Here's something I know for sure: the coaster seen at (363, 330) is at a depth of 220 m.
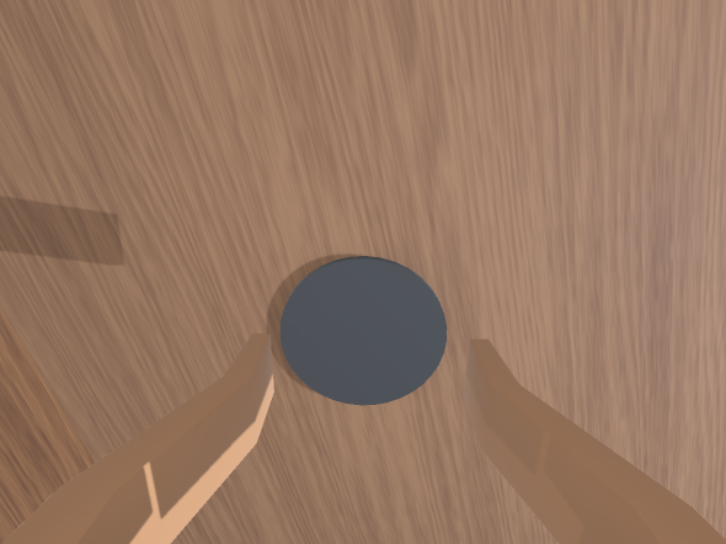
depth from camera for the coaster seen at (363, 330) It looks closer to 224 millimeters, so I'd double-check that 220 m.
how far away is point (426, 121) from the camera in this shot It's roughly 191 millimeters from the lens.
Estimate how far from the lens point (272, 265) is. 216 millimeters, roughly.
